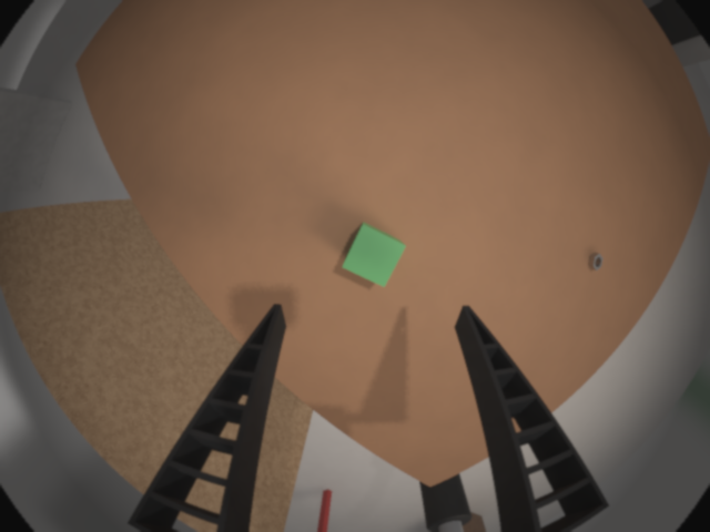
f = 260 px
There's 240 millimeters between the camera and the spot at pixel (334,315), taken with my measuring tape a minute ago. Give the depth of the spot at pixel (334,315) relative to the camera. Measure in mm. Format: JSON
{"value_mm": 240}
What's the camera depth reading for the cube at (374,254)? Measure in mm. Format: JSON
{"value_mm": 190}
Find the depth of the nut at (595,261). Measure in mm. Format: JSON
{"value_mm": 207}
